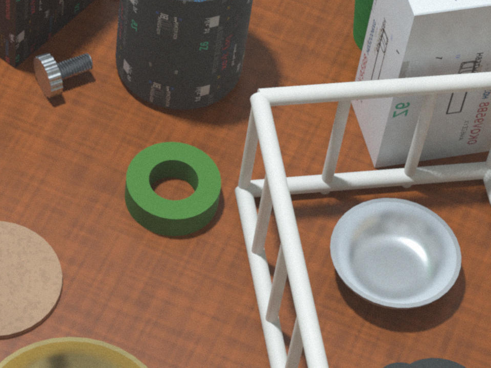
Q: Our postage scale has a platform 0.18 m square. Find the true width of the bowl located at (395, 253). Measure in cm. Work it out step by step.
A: Depth: about 123.2 cm
Edge pixels: (331, 253), (460, 253)
Apparent size = 460 - 331 = 129 px
Focal length: about 1970 px
Actual size = depth * apparent size / focal length = 123.2 * 129 / 1970 = 8.1 cm
